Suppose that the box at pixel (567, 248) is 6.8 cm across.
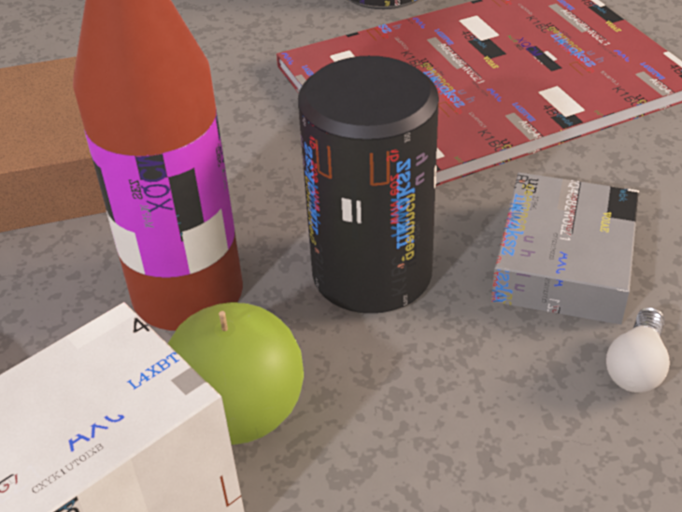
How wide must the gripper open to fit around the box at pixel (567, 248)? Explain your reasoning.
Real span ≈ 6.8 cm, as given
No estimate is needed, so the answer is 6.8 cm.
